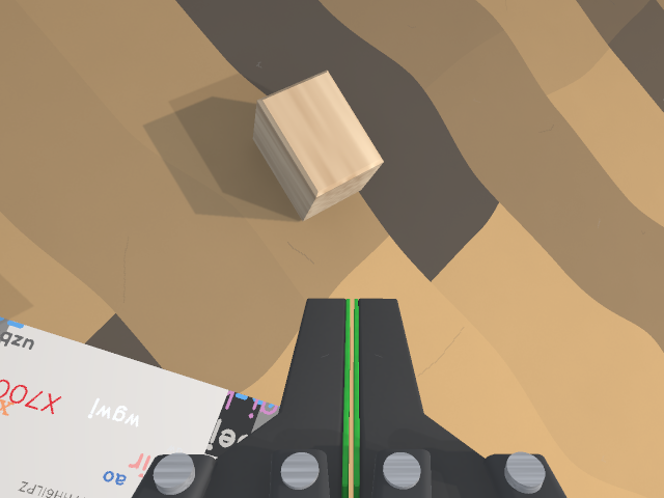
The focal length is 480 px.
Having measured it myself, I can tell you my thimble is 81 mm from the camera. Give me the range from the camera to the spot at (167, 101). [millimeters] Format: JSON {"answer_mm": 195}
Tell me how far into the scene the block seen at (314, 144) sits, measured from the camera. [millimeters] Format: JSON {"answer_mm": 167}
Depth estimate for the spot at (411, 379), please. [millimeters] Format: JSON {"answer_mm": 74}
